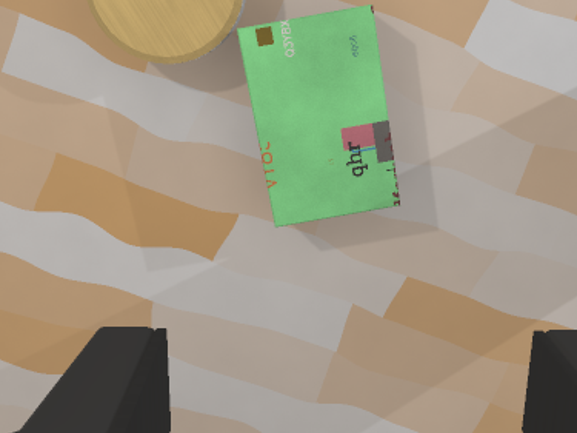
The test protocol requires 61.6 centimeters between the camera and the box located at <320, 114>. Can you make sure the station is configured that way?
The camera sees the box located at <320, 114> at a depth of 34.9 centimeters.
